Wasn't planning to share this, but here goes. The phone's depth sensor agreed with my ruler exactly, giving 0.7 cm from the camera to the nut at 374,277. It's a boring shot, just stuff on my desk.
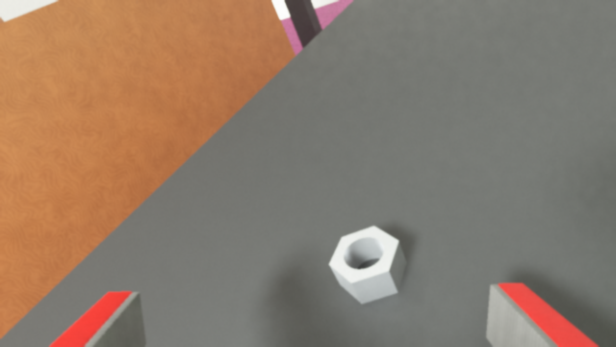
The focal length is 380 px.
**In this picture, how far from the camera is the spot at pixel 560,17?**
28 cm

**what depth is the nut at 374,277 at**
That 0.7 cm doesn't fit this picture. I'd estimate 14.2 cm.

